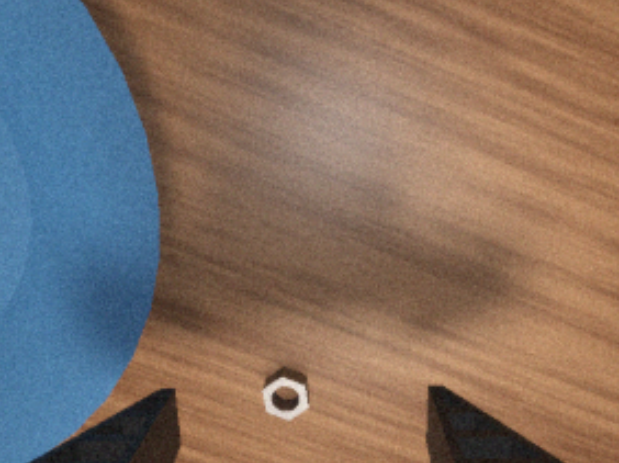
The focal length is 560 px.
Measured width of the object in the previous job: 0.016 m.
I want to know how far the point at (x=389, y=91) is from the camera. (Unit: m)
0.15 metres

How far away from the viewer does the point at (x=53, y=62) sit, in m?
0.142 metres

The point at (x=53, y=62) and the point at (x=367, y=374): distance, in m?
0.122 metres

